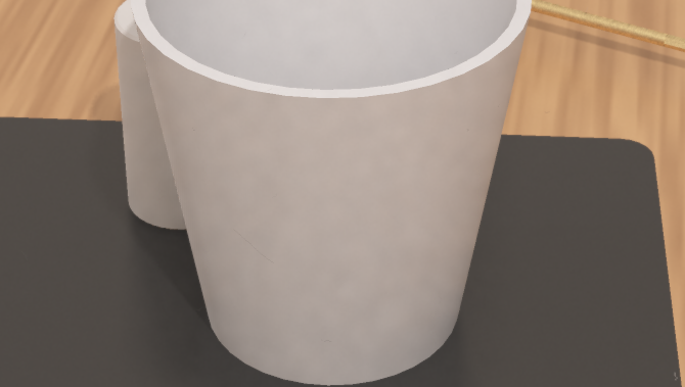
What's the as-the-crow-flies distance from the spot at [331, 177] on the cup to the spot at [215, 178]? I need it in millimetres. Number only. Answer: 26
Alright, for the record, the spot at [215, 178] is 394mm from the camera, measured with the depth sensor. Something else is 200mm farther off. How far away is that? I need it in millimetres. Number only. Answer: 594
